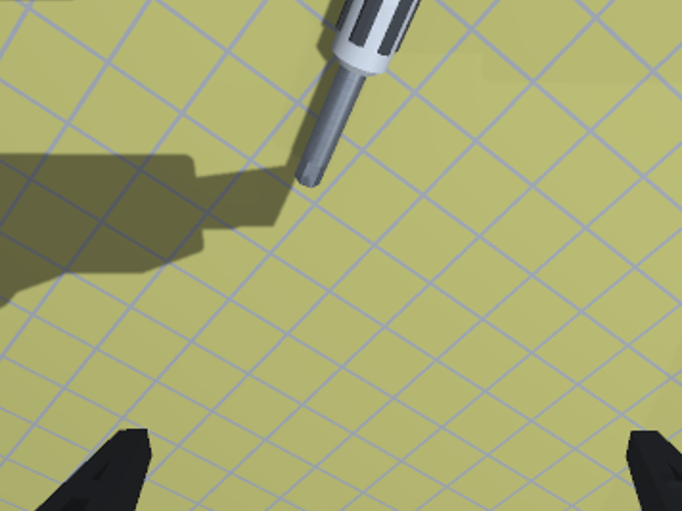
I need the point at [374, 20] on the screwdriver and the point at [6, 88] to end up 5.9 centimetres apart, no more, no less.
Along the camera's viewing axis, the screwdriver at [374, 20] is 23.6 centimetres out.
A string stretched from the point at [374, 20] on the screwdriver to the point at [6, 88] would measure 13.6 centimetres.
